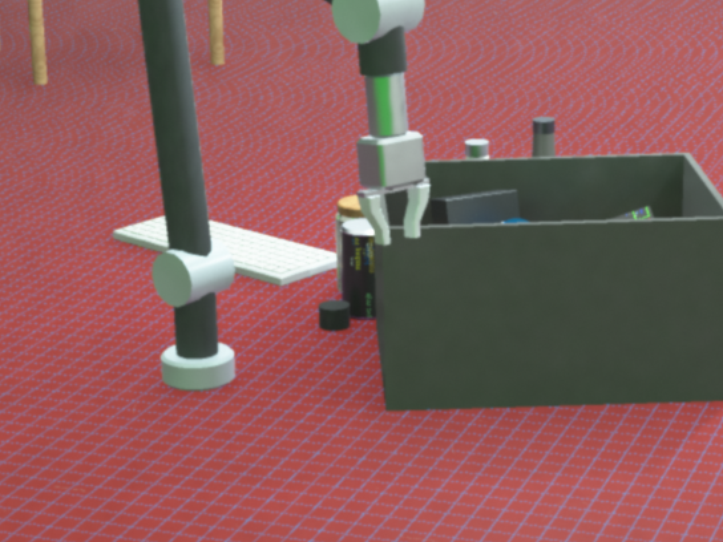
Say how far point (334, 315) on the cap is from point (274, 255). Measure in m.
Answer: 0.3
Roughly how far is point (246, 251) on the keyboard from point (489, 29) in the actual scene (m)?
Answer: 1.8
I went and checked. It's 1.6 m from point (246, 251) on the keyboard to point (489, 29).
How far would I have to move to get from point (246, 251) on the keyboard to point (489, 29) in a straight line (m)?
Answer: 1.6
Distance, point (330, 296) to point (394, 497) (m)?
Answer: 0.6
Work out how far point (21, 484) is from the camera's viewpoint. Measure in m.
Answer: 2
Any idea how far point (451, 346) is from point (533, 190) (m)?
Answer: 0.3
